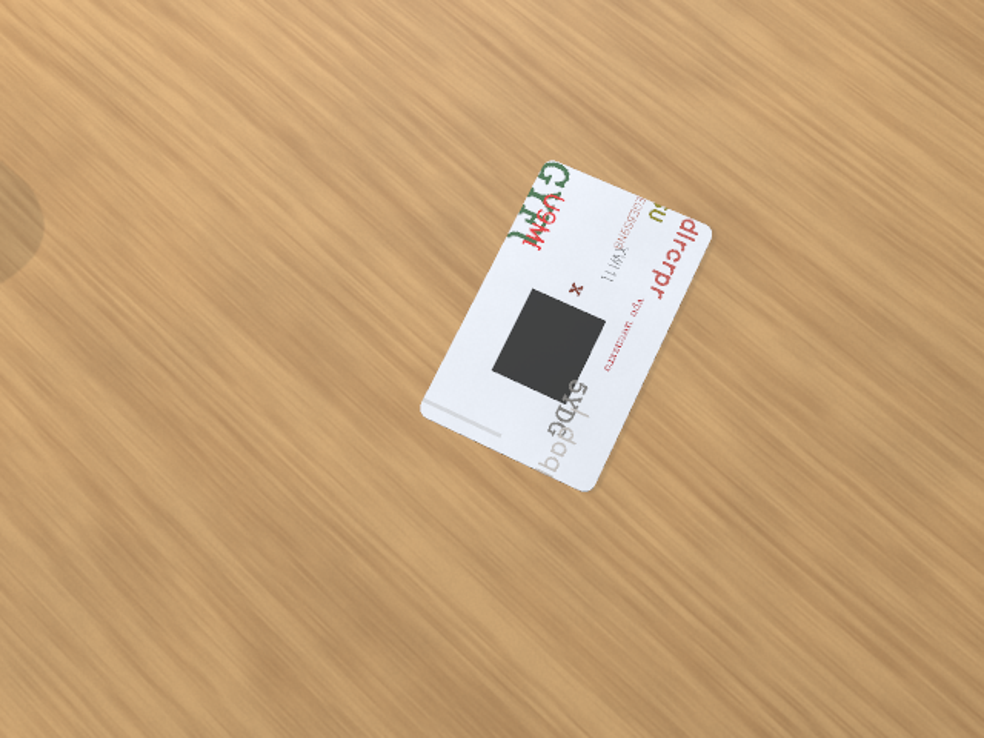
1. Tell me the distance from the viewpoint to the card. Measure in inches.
13 inches
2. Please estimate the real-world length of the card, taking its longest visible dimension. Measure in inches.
3.4 inches
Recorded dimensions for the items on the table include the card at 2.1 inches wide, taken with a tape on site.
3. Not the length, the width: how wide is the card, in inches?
2.1 inches
